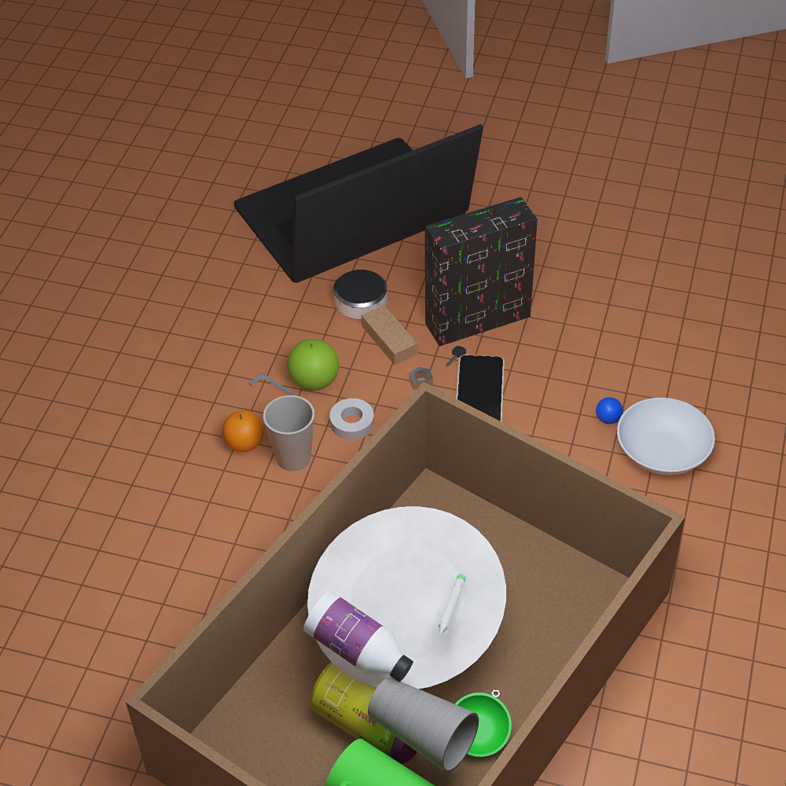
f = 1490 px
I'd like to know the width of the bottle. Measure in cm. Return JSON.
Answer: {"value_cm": 6}
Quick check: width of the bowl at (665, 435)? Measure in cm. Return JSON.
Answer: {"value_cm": 14}
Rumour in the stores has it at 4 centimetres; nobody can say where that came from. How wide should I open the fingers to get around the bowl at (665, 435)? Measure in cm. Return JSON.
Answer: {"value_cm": 14}
